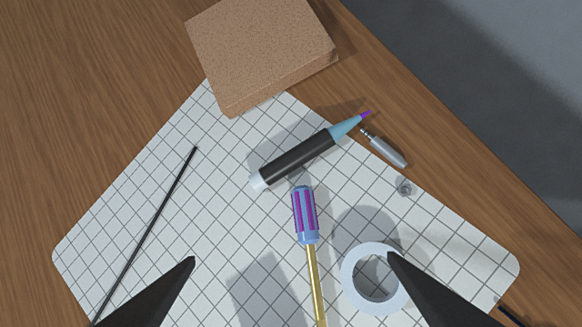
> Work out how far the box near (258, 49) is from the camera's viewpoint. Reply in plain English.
I'd estimate 285 millimetres.
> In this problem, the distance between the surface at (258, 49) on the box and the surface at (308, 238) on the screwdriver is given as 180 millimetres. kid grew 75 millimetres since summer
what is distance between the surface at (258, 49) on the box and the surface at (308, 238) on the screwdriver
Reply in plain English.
I'll go with the given 180 millimetres.
